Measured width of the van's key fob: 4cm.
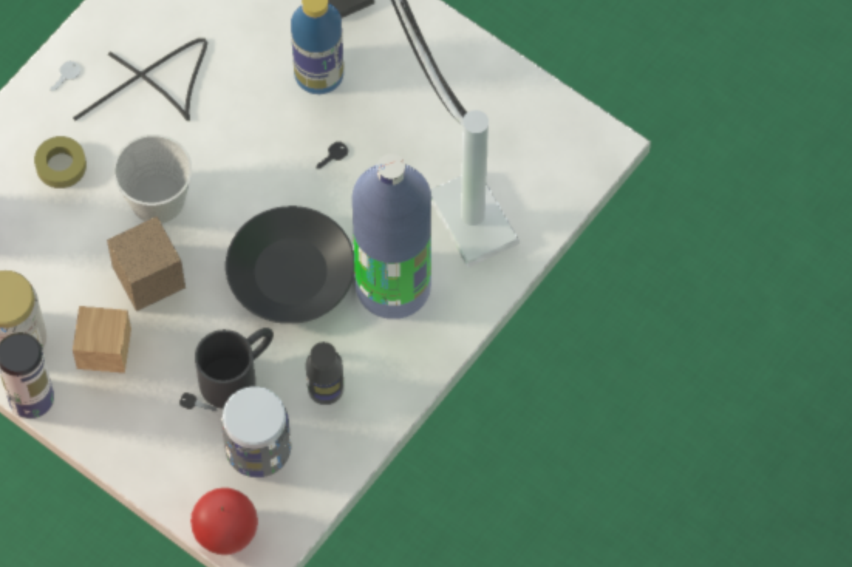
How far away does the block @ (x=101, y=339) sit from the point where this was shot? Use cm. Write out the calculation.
Actual span ≈ 6.2 cm
Endpoints: (75, 337), (129, 341)
Span in pixels = √((129 − 75)² + (341 − 337)²) = 54 px
Focal length ≈ 3290 px
Distance = focal length × actual span / span in pixels = 3290 × 6.2 / 54 = 377.7 cm
